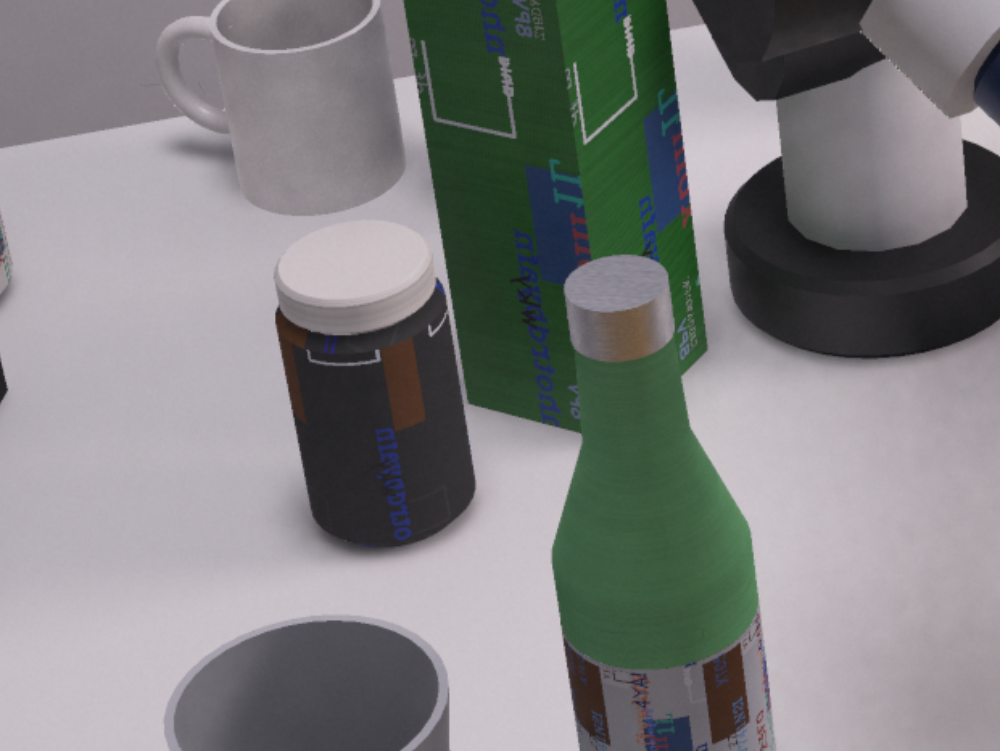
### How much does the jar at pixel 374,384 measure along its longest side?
About 118 millimetres

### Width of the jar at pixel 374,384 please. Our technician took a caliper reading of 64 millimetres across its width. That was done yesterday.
64 millimetres

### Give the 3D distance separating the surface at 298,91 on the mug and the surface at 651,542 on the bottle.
About 541 millimetres

